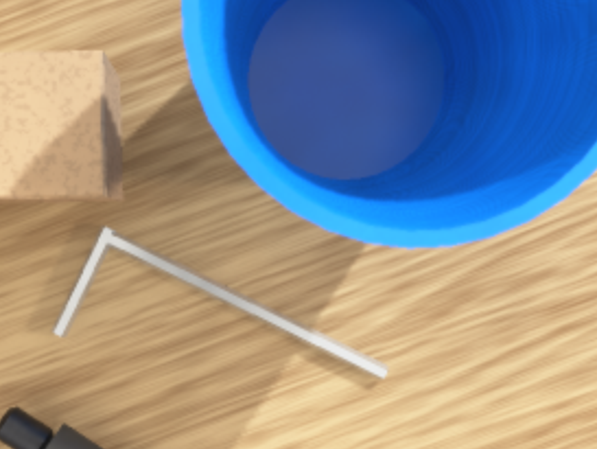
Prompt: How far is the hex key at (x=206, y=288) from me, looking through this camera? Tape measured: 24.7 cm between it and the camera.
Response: Depth: 24.7 cm.

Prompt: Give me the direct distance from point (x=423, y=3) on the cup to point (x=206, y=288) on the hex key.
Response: Straight line: 9.1 cm.

